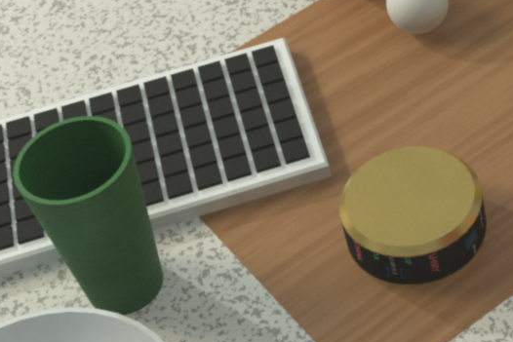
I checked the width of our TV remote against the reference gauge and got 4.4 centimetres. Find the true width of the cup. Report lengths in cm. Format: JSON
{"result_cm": 5.8}
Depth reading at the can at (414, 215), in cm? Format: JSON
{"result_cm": 81.7}
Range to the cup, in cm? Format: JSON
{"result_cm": 77}
